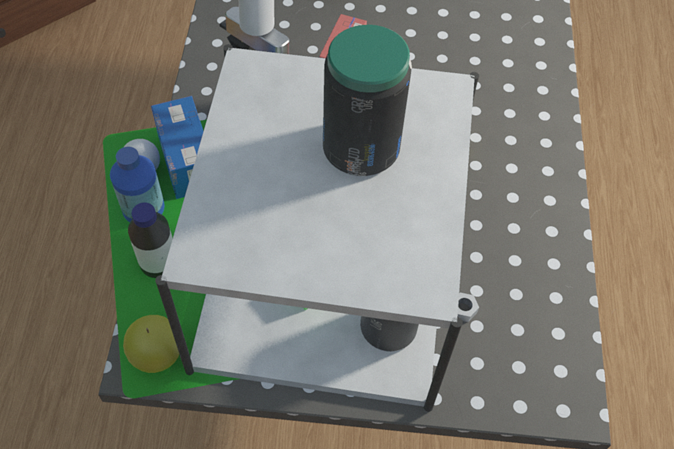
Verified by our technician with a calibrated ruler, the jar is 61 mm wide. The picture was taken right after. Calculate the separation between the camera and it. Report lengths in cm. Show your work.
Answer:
Physical size: about 6.1 cm (given)
Edge pixels: (323, 98), (407, 101)
Size in pixels = sqrt((407 - 323)^2 + (101 - 98)^2) = 84 px
Focal length: about 840 px
Distance = focal length * physical size / size in pixels = 840 * 6.1 / 84 = 61.0 cm
